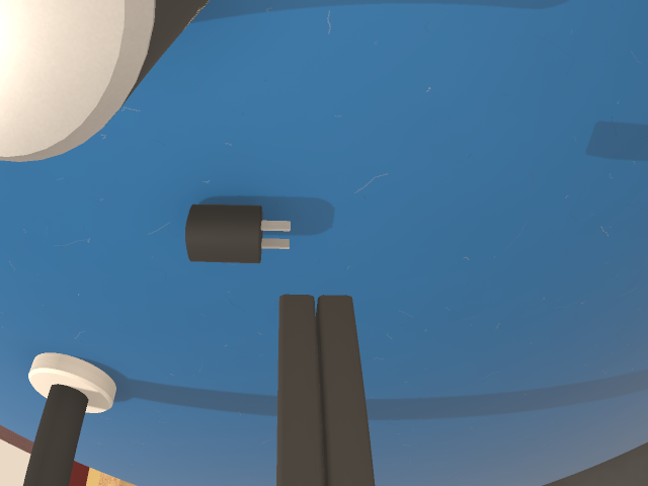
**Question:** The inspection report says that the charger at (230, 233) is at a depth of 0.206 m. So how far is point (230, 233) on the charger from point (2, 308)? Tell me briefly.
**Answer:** 0.241 m

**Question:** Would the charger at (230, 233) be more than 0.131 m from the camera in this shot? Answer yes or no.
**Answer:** Yes

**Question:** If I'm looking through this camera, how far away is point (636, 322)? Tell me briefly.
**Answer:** 0.346 m.

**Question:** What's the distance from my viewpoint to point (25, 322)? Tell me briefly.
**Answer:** Depth: 0.295 m.

